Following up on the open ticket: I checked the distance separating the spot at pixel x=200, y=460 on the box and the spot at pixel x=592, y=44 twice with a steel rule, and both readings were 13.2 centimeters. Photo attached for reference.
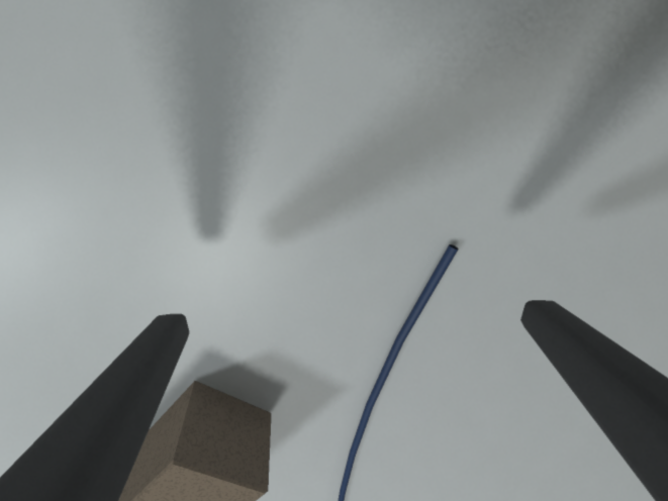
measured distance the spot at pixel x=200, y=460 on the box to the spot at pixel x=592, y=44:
13.2 centimeters
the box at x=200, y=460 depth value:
9.3 centimeters
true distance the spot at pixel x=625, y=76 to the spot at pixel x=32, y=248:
13.8 centimeters
